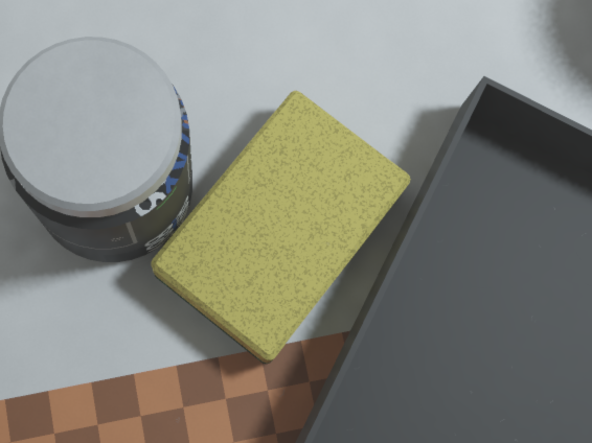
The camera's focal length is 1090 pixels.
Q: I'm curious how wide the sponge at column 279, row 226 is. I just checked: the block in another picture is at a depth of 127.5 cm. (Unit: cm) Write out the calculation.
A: Depth ≈ 42.2 cm
Opposite edges: (220, 177), (340, 272)
Size in the image = √((340 - 220)² + (272 - 177)²) = 153 px
Actual size = depth · size in the image / focal length = 42.2 · 153 / 1090 = 5.9 cm
